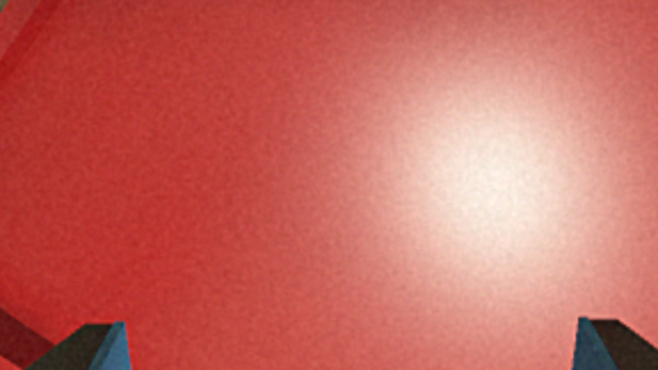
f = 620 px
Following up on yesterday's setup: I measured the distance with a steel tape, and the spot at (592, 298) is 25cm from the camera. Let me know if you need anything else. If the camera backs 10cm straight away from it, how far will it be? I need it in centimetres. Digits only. 35
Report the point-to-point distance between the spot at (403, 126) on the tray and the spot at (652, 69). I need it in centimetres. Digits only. 8.9
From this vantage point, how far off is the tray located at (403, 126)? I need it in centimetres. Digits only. 22.5
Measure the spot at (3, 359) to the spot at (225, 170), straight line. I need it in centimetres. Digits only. 11.8
